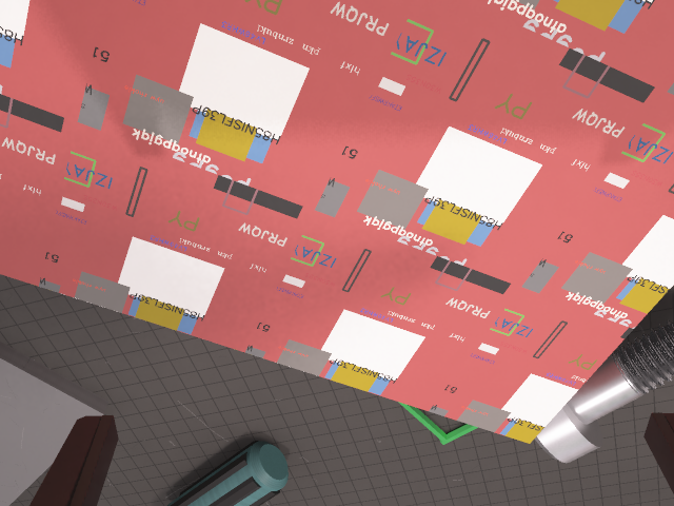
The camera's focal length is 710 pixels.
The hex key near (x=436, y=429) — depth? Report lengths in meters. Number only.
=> 0.315
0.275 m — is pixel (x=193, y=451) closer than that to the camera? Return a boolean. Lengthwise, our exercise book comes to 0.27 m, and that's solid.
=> false
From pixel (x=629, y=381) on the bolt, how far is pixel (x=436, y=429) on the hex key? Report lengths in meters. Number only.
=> 0.088
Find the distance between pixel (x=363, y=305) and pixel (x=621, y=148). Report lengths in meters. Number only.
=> 0.076
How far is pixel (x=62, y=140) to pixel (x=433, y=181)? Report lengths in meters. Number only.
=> 0.089
